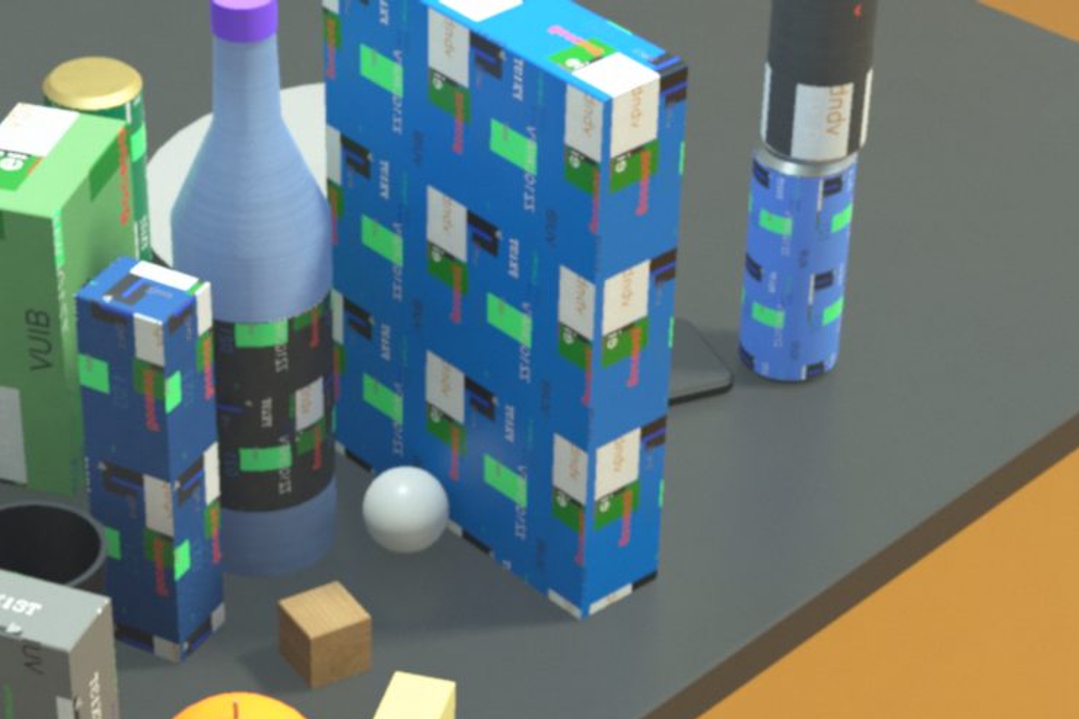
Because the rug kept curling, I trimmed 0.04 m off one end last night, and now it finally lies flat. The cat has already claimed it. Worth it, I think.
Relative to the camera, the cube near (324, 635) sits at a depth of 1.53 m.
